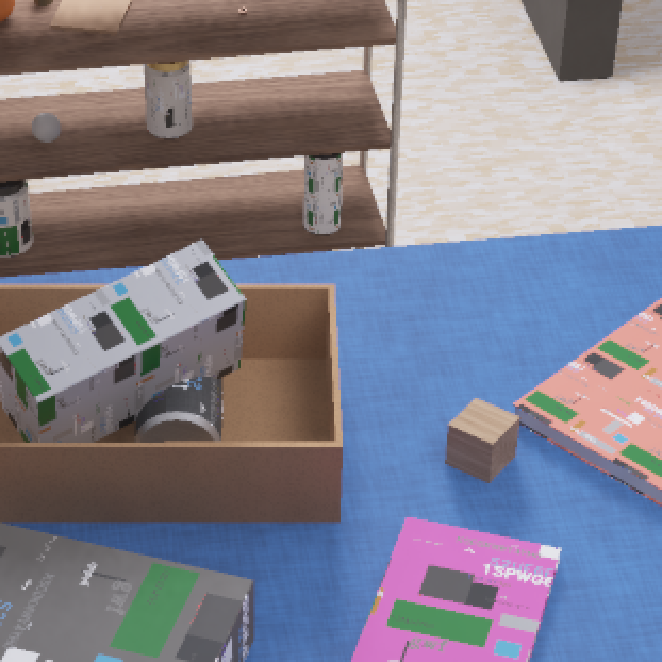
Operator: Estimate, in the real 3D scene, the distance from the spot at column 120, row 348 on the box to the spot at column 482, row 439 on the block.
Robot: About 0.29 meters
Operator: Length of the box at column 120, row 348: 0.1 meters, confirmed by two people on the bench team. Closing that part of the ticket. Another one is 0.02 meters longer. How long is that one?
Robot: 0.12 meters
